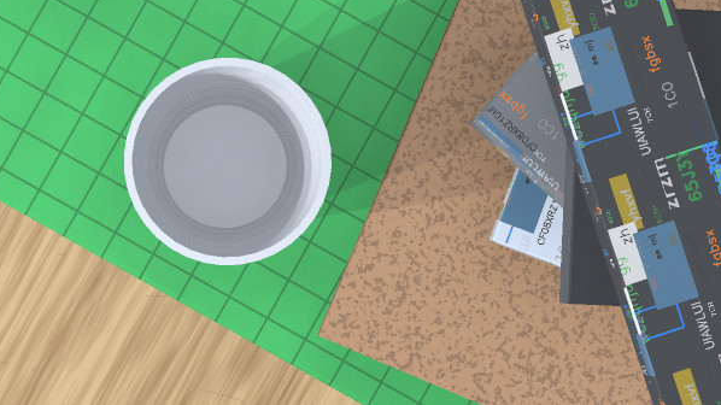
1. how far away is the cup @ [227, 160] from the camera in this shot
182 cm
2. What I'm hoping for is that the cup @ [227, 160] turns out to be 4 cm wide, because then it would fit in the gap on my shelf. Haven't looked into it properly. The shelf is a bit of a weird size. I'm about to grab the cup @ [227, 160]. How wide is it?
8 cm
